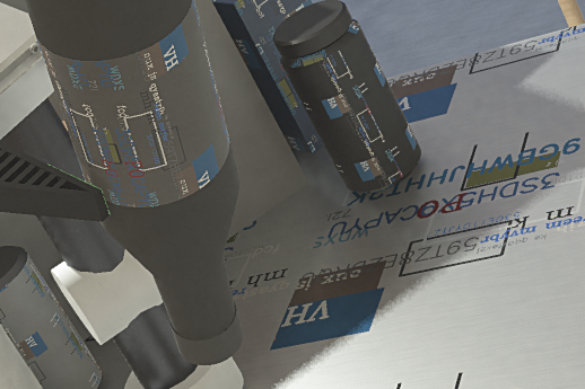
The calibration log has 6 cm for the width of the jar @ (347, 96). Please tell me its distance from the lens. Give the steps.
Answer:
Physical size ≈ 6.0 cm (as stated)
Edges: (309, 116), (385, 78)
Apparent size = √((385 − 309)² + (116 − 78)²) = 85 px
Focal length ≈ 1620 px
Depth = focal length × physical size ÷ apparent size = 1620 × 6.0 ÷ 85 = 114.4 cm
